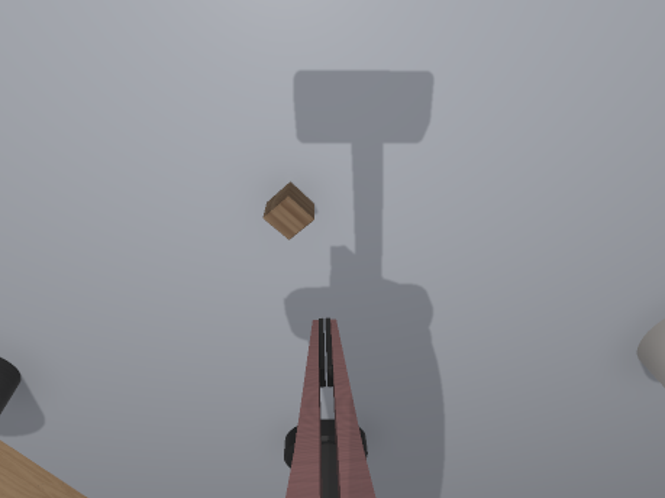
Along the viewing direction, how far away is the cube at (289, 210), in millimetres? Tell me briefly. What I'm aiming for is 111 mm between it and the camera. 195 mm from the camera.
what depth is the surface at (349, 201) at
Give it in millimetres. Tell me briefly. 217 mm from the camera.
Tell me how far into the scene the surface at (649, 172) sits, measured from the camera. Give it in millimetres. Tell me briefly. Close to 213 mm.
